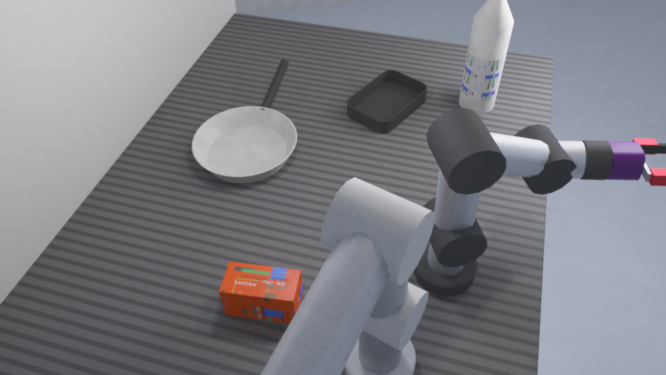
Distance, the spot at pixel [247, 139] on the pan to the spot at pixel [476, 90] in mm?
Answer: 564 millimetres
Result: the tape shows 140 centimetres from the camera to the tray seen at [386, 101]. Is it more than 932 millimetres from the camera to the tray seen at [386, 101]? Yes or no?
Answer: Yes
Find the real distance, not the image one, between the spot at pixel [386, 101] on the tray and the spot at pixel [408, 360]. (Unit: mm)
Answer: 707 millimetres
